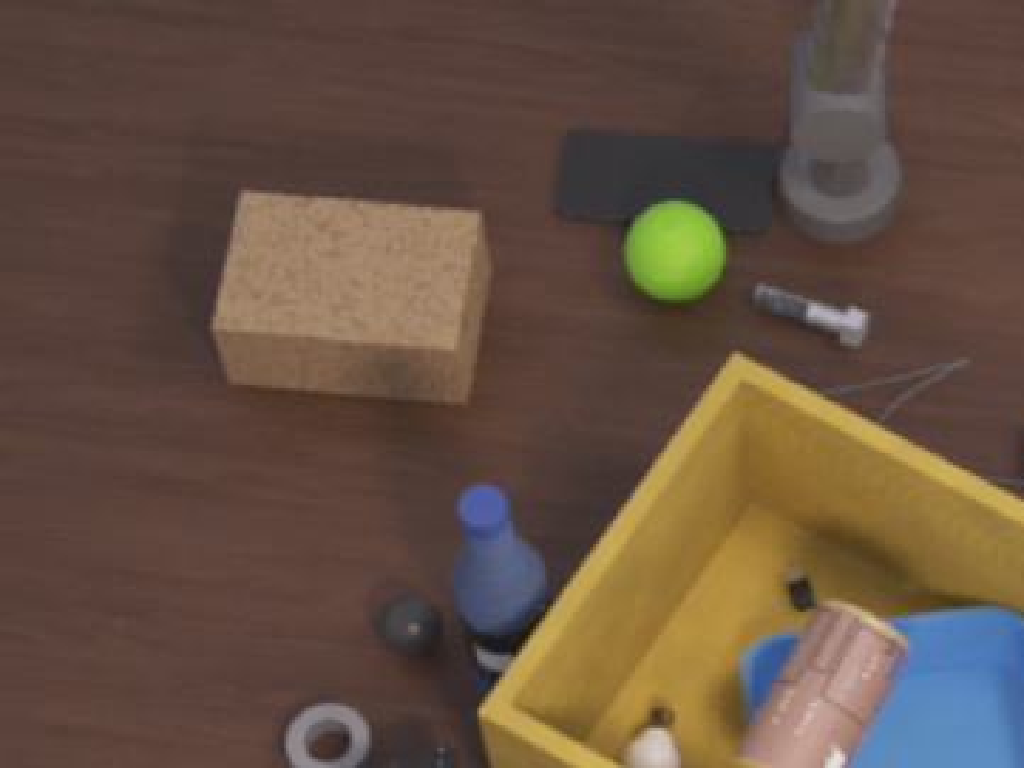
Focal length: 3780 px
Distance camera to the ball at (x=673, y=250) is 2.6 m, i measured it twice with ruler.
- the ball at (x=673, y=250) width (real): 0.07 m.
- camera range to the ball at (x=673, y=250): 2.6 m.
